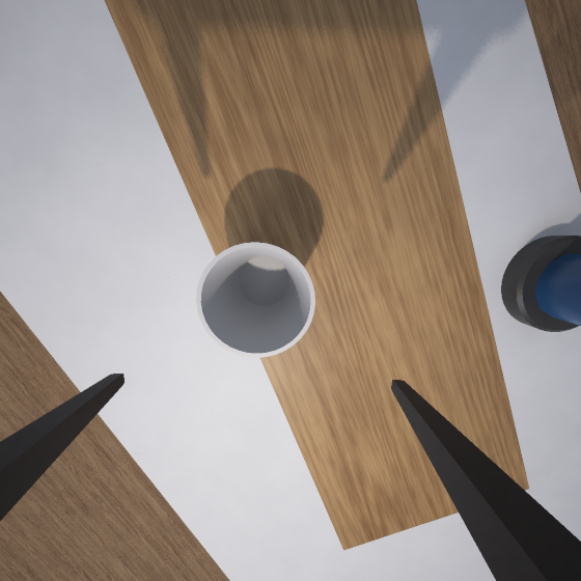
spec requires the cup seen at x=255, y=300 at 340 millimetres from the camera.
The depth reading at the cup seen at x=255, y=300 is 255 millimetres.
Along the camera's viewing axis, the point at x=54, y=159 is 230 millimetres out.
